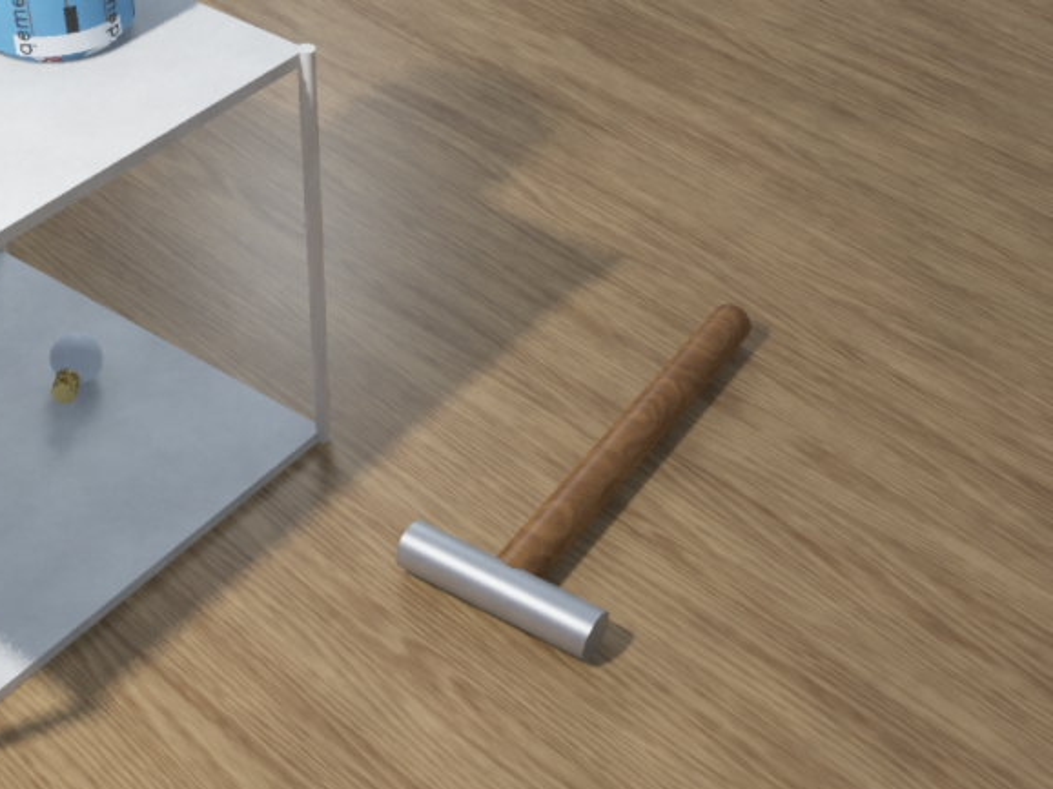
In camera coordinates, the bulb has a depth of 0.927 metres.
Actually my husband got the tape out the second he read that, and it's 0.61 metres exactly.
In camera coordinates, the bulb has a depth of 0.61 metres.
